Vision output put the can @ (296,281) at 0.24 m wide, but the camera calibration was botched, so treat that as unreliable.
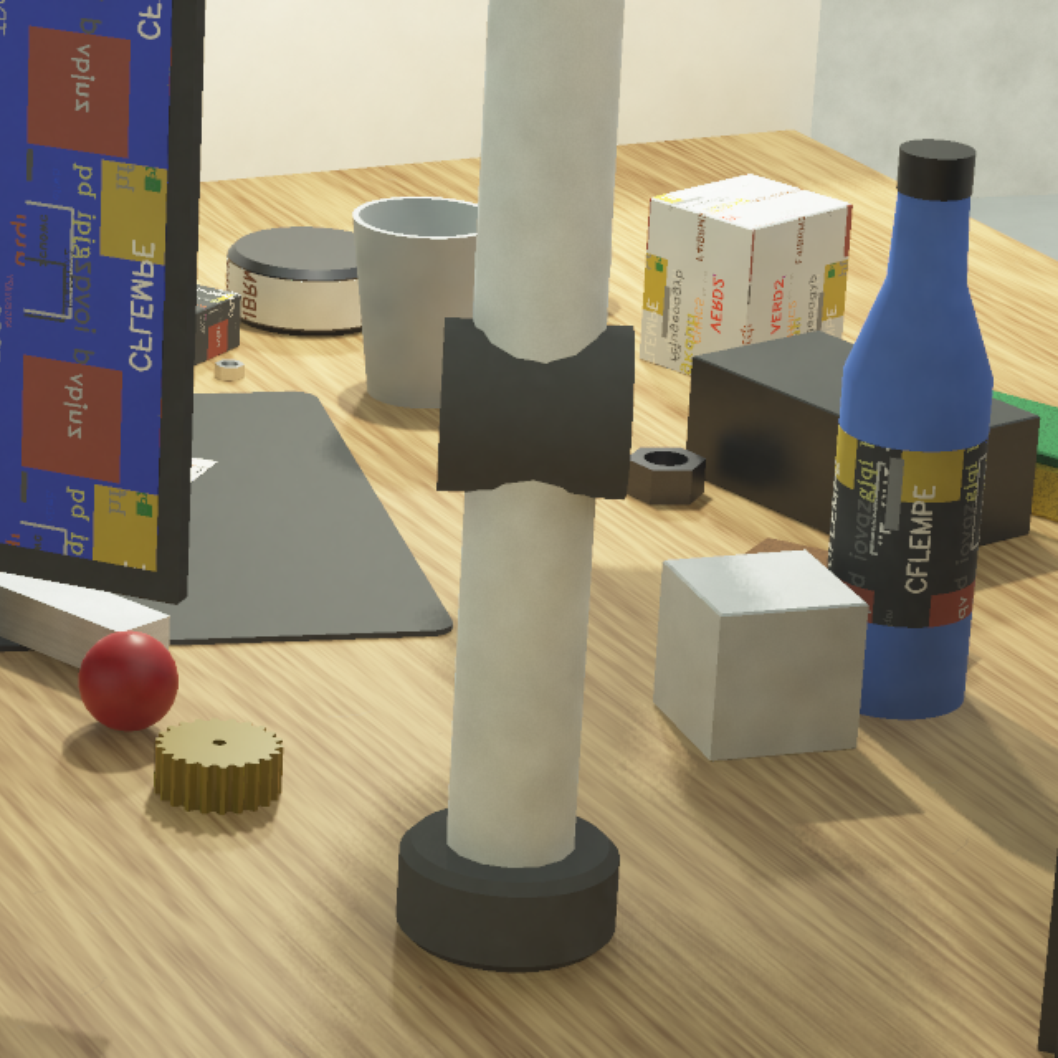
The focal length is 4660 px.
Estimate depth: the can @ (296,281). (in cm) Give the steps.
Actual size ~ 6.8 cm
Edges: (227, 281), (357, 281)
Size in pixels = 357 - 227 = 130 px
Depth = focal length * actual size / size in pixels = 4660 * 6.8 / 130 = 243.8 cm
